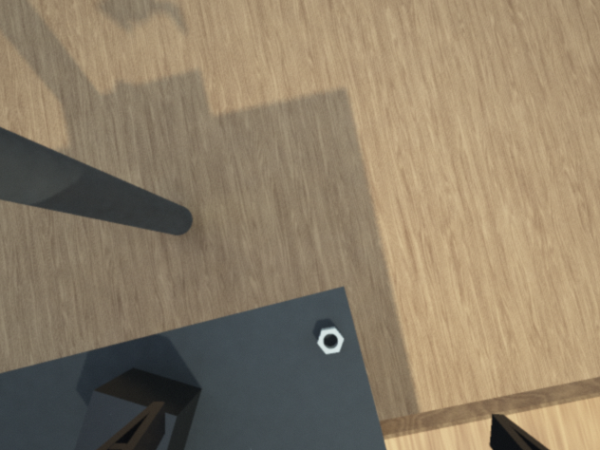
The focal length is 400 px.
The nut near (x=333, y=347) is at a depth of 27.9 cm.
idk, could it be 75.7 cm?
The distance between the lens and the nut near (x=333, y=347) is 27.9 cm.
